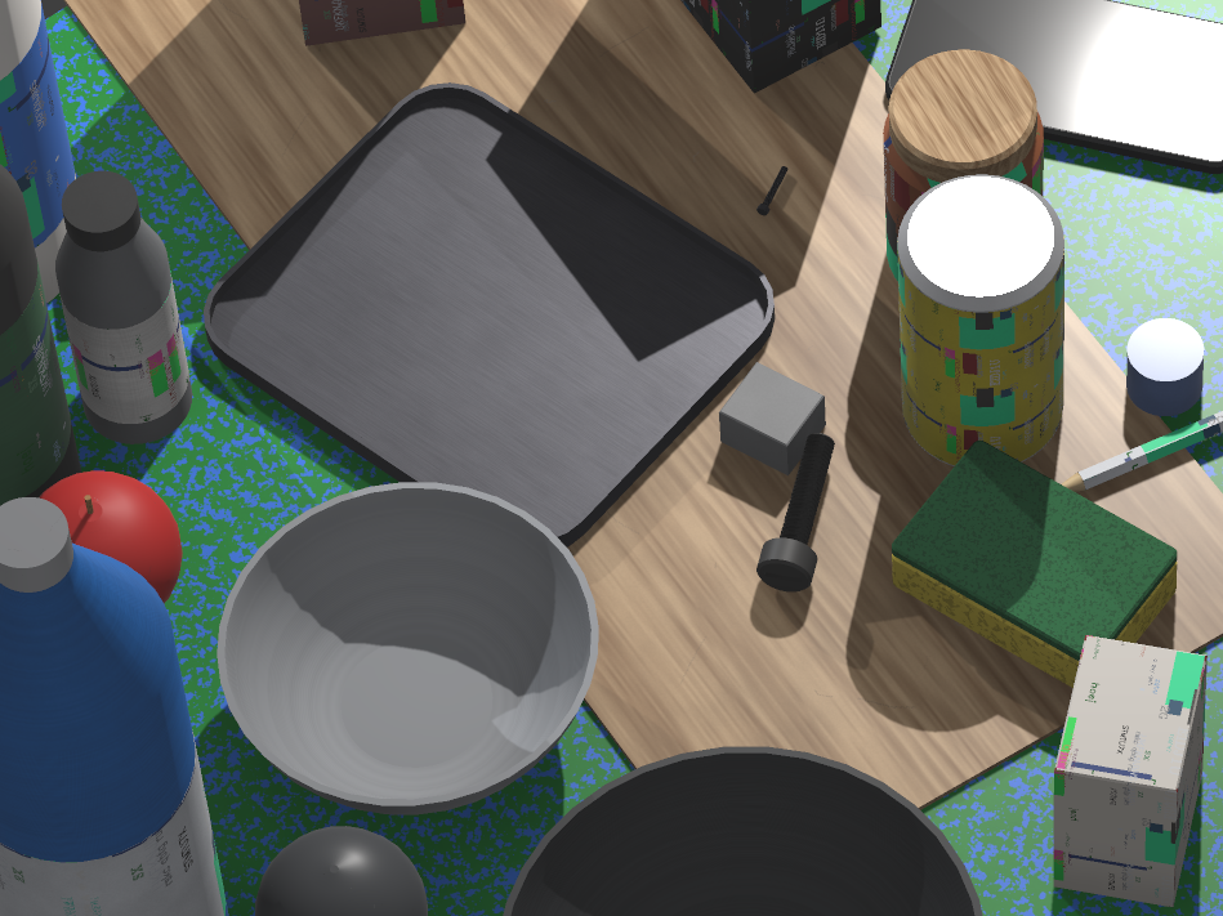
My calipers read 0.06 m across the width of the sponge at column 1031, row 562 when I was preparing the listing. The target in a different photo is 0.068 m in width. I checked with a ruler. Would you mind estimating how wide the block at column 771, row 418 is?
For the block at column 771, row 418, the width is 0.03 m.
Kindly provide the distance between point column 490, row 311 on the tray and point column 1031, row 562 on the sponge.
The direct distance between point column 490, row 311 on the tray and point column 1031, row 562 on the sponge works out to 0.23 m.
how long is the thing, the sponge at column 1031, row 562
The longest visible dimension of the sponge at column 1031, row 562 is 0.09 m.
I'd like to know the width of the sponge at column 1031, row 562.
Width-wise, the sponge at column 1031, row 562 comes in at 0.06 m.
